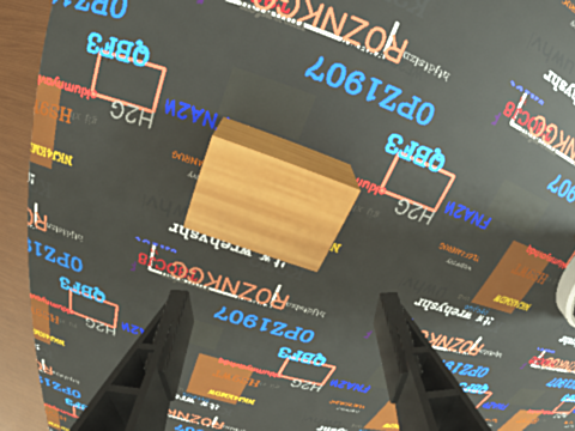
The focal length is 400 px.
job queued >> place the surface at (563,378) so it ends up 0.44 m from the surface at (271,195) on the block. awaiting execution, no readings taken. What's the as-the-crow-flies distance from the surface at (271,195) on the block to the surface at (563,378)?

about 0.384 m

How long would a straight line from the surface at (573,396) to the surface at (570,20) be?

about 0.413 m

